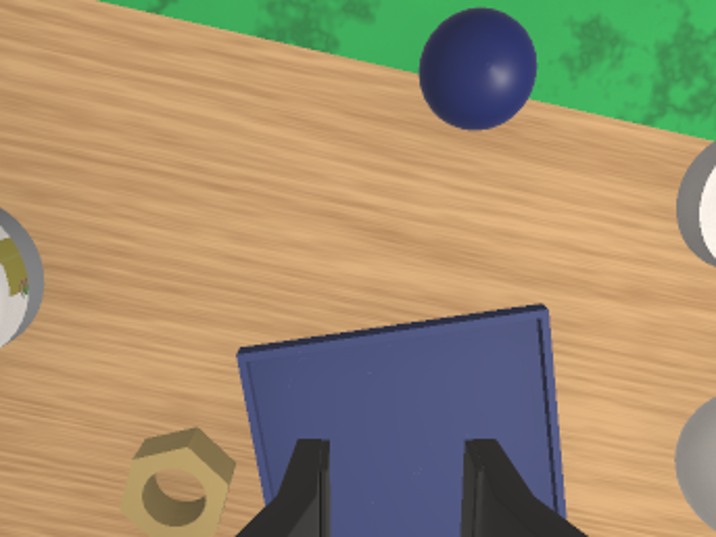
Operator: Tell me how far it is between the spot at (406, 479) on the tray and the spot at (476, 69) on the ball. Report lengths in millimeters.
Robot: 164mm.
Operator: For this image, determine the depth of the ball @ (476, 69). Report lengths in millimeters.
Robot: 235mm.
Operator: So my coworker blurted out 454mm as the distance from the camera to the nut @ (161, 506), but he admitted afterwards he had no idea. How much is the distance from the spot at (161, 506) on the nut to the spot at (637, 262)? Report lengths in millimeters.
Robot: 214mm.
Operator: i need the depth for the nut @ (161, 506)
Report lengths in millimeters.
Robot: 291mm.
